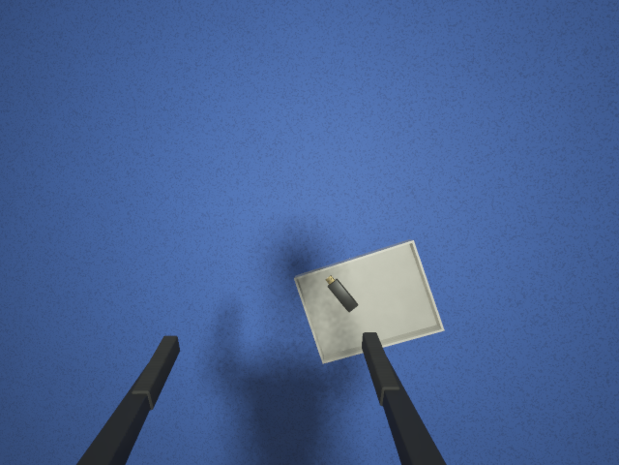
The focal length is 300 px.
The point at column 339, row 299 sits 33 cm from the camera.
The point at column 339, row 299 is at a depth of 33 cm.
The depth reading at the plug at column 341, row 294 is 33 cm.
